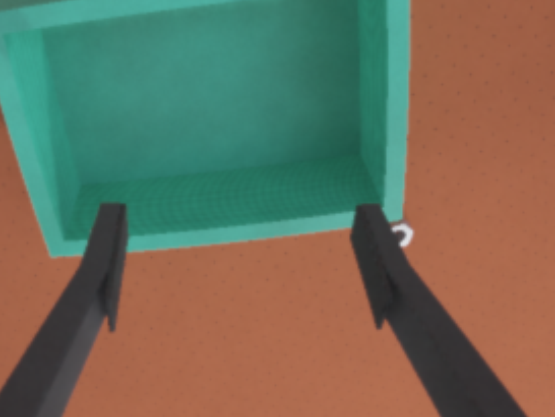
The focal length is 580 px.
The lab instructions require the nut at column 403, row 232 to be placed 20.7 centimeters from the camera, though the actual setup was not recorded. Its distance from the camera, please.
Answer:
26.7 centimeters
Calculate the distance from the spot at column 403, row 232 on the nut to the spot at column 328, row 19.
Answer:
11 centimeters
